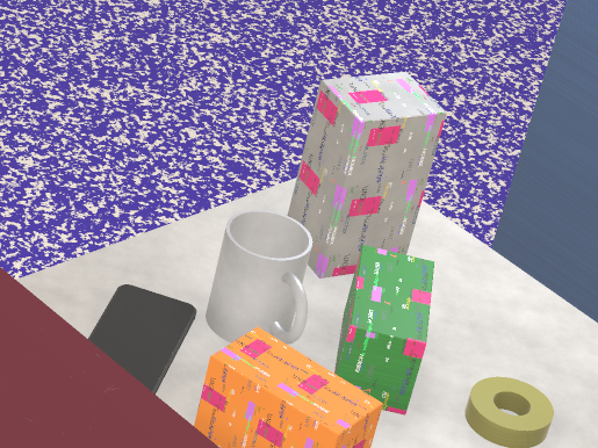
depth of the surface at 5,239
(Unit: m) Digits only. 3.22
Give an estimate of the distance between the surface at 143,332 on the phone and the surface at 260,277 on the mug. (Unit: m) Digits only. 0.11
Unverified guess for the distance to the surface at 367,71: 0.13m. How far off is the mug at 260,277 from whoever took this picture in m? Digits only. 1.98
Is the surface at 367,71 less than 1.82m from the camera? No
